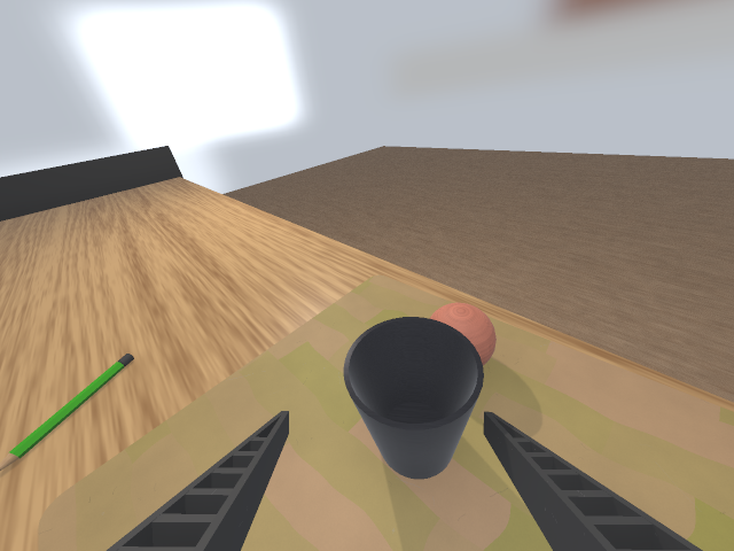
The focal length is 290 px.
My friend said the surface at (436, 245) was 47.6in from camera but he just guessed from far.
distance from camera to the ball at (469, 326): 8.5in.
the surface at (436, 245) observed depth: 80.2in.
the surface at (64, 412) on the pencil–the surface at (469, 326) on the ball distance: 14.1in.
